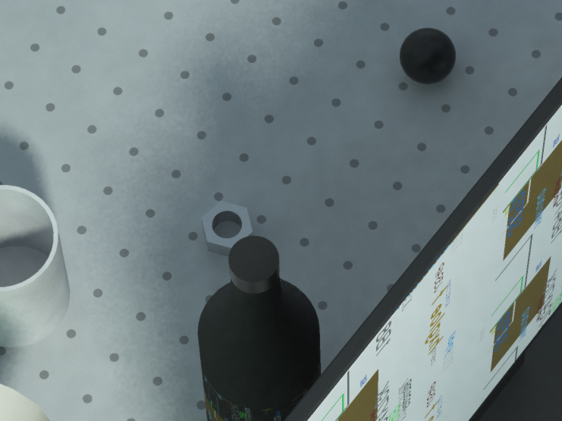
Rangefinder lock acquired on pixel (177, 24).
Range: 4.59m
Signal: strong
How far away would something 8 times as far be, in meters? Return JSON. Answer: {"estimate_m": 36.72}
